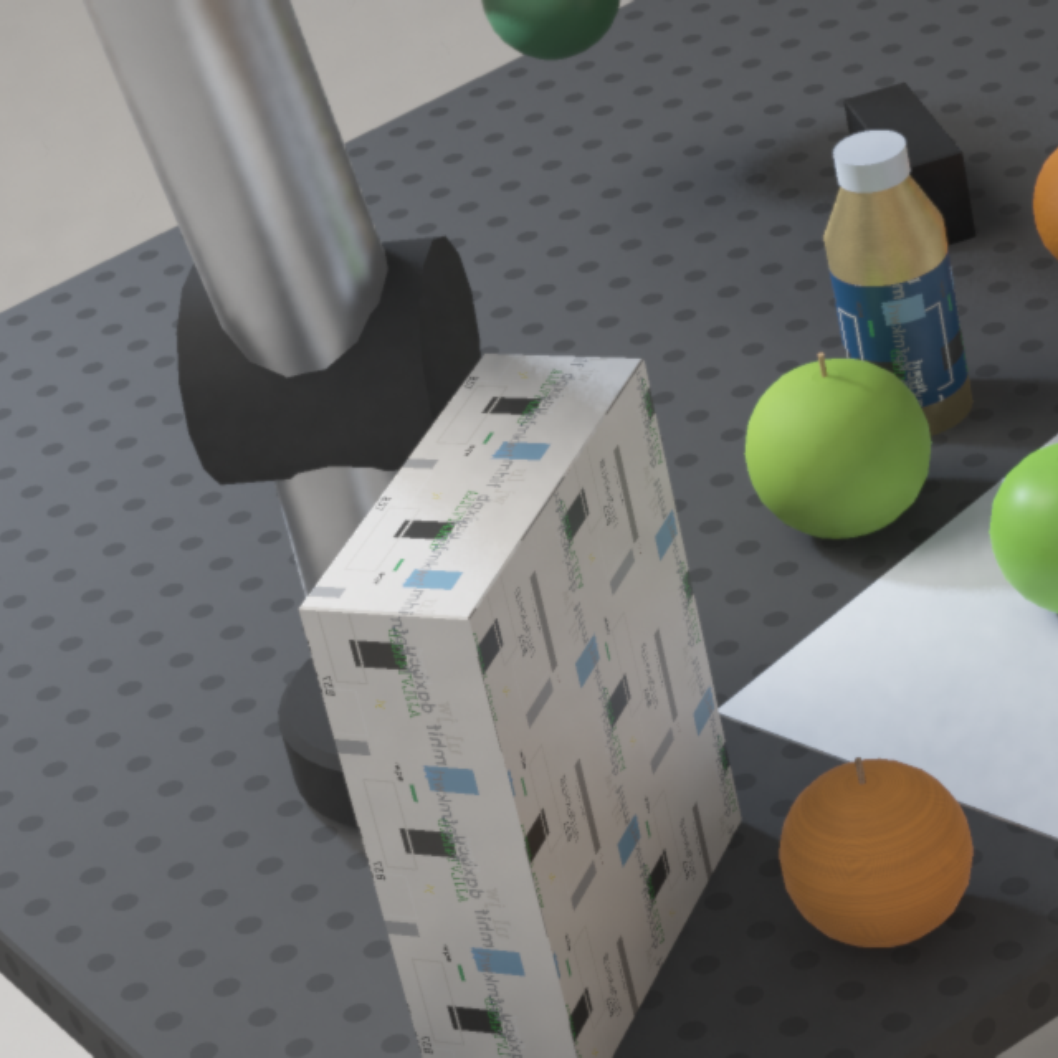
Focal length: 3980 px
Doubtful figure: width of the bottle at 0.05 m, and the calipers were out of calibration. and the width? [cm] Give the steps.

Distance from the camera: about 166.8 cm
Endpoints: (833, 295), (951, 274)
Apparent span = sqrt((951 - 833)^2 + (295 - 274)^2) = 120 px
True span = distance from the camera * apparent span / focal length = 166.8 * 120 / 3980 = 5.0 cm
